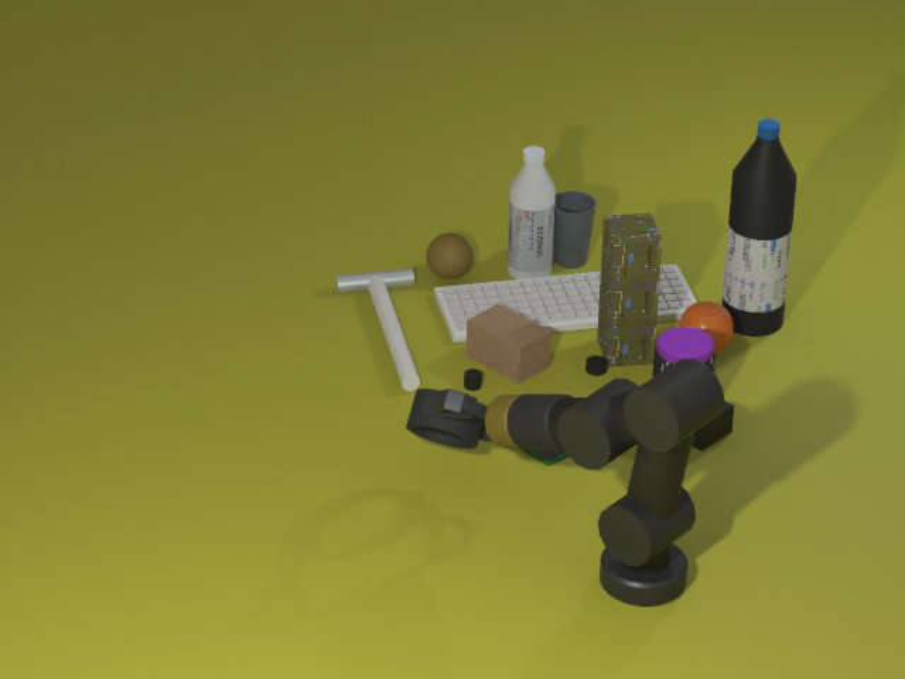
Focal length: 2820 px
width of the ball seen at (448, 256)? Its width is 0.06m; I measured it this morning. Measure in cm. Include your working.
Real size = 6.0 cm (your figure)
Answer: 6.0 cm
